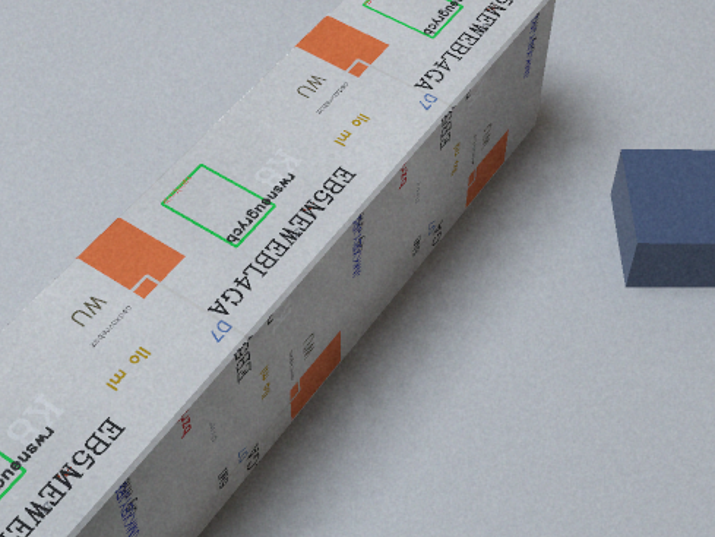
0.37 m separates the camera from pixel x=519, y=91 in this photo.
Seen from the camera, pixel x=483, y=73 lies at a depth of 0.338 m.
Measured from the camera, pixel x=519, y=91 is 0.37 m away.
